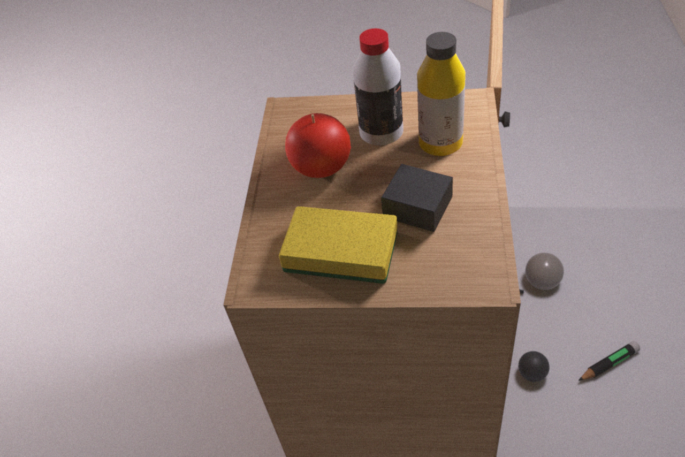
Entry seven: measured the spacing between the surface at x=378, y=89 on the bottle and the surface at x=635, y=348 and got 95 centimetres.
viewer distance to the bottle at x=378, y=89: 100 centimetres.
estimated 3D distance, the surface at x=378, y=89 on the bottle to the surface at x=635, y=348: 95 centimetres.
